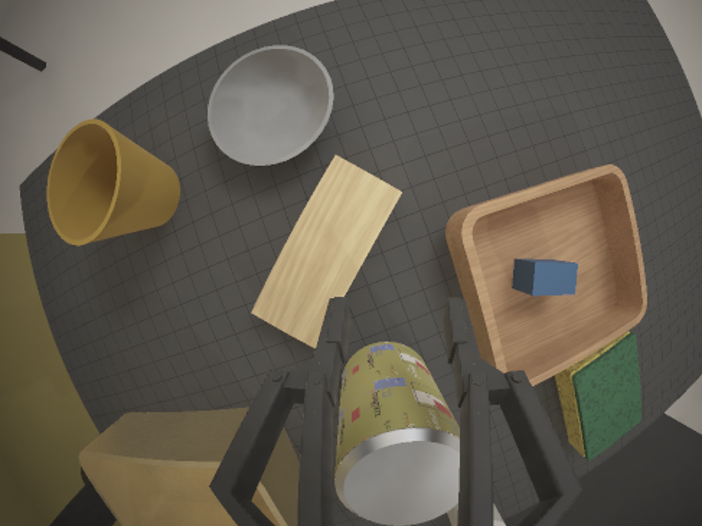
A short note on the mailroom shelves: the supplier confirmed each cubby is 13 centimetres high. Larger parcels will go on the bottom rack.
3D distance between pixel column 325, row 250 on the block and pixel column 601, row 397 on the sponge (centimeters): 25.9
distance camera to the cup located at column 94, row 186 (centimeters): 18.7
